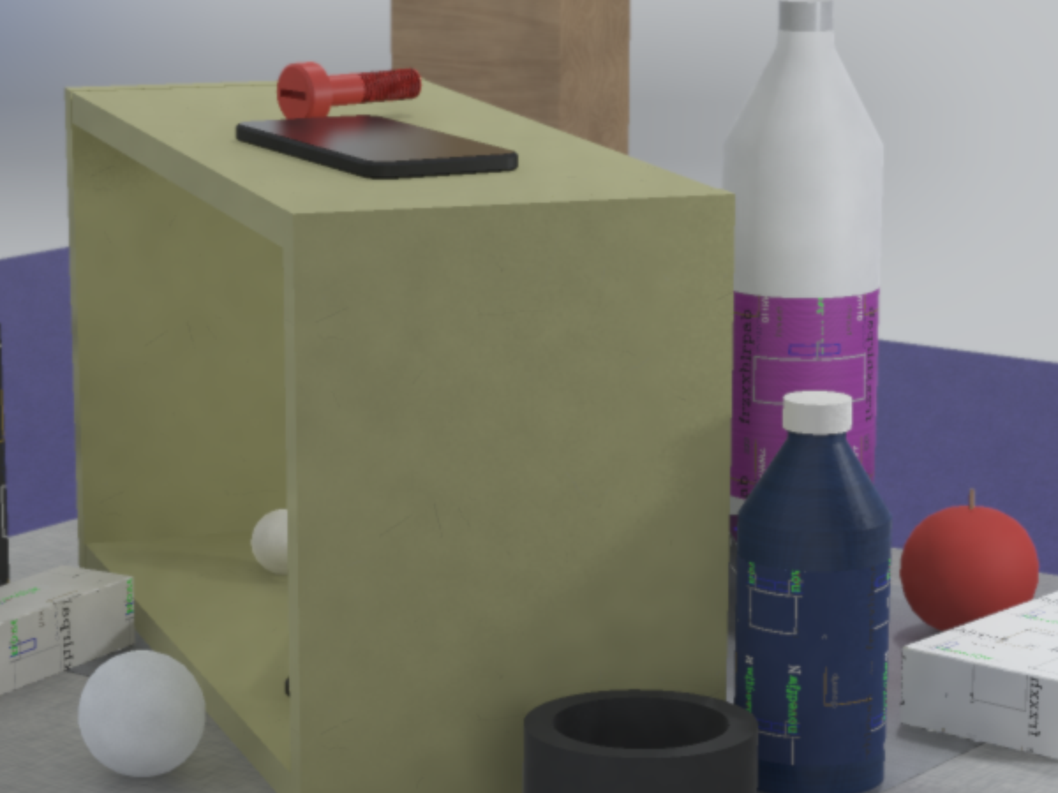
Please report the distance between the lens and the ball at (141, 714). About 1.53 metres.
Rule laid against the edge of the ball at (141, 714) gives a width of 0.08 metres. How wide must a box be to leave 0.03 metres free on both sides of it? 0.14 metres.
